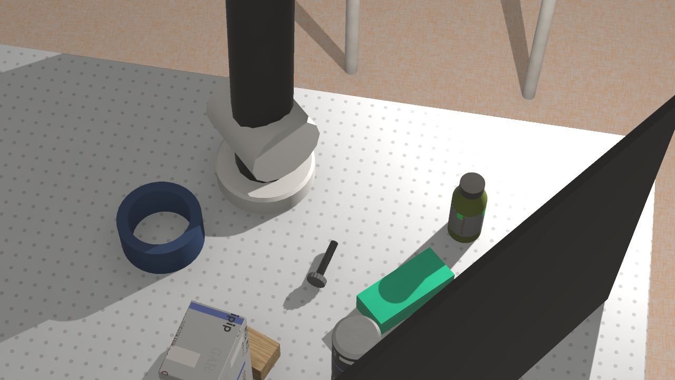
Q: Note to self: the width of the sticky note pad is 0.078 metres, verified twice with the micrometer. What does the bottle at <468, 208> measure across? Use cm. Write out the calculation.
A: Depth ≈ 152.3 cm
Opposite edges: (451, 204), (485, 210)
Size in pixels = √((485 - 451)² + (210 - 204)²) = 35 px
Focal length ≈ 1280 px
True size = depth × size in pixels / focal length = 152.3 × 35 / 1280 = 4.2 cm
